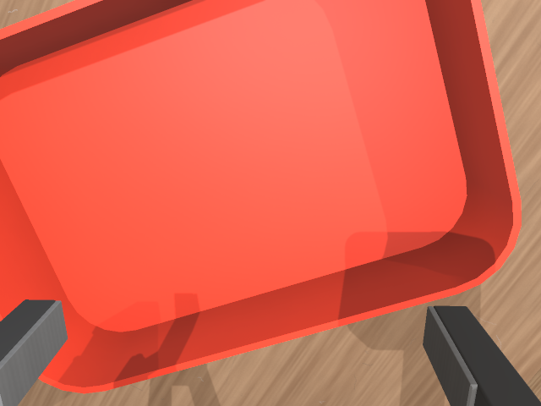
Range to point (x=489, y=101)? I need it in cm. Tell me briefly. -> 19.6 centimeters from the camera.
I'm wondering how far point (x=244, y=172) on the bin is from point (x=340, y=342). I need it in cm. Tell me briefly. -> I'd say 12.7 centimeters.
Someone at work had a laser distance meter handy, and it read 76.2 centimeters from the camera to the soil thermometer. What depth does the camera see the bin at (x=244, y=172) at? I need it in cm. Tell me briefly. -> That's 26.1 centimeters.
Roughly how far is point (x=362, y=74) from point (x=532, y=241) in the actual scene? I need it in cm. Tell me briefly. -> Somewhere around 14.4 centimeters.
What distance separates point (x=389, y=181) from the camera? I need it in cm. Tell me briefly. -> The camera is 25.9 centimeters from point (x=389, y=181).
